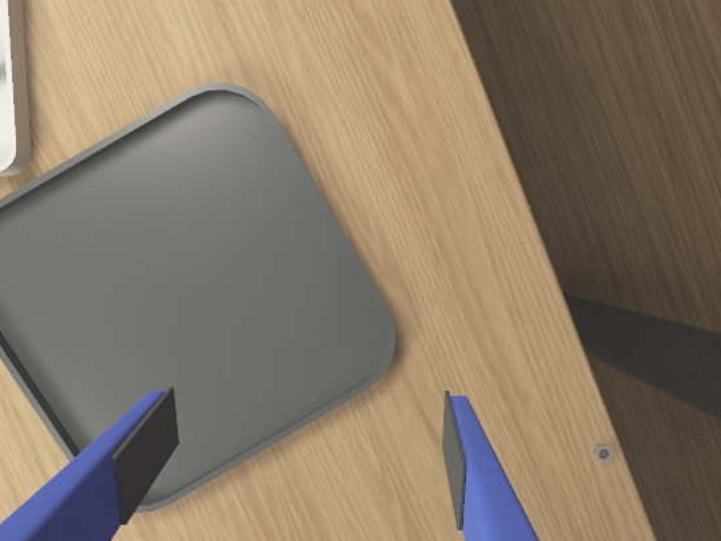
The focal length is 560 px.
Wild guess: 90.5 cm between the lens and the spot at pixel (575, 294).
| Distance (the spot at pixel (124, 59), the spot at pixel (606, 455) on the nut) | 38.2 cm |
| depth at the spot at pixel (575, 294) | 119.5 cm |
